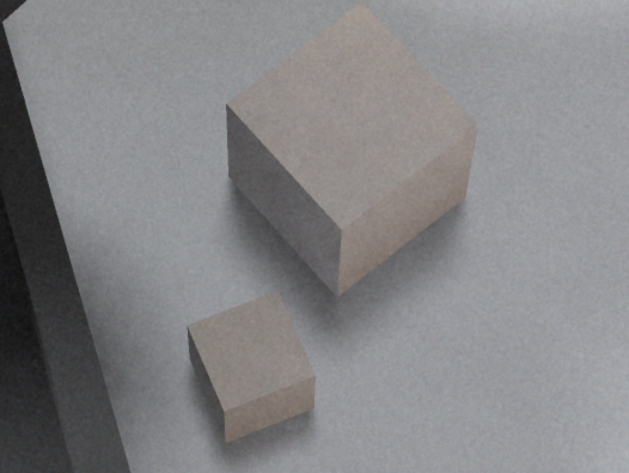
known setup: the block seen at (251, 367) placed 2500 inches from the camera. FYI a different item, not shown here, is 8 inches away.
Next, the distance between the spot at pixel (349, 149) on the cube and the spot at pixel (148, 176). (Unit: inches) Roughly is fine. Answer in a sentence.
They're about 3 inches apart.
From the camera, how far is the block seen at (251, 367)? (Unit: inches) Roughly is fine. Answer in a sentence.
I think there's been a mix-up: it looks like 27 inches, not 2500 inches.
